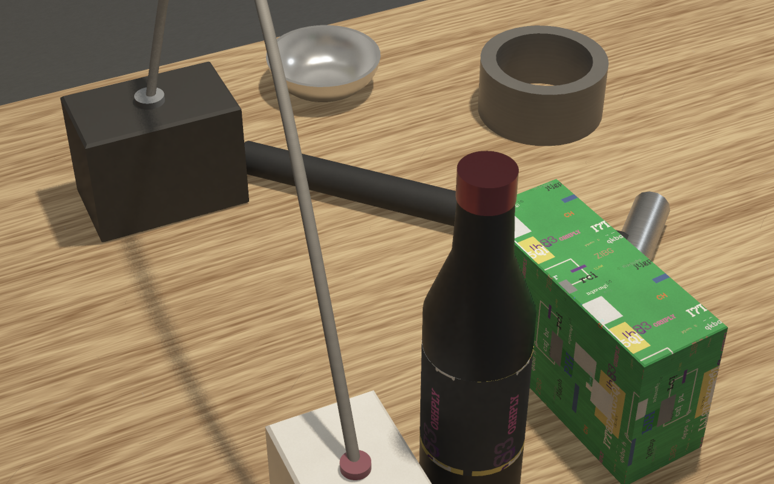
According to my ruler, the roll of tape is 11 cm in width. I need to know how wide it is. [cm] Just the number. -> 11
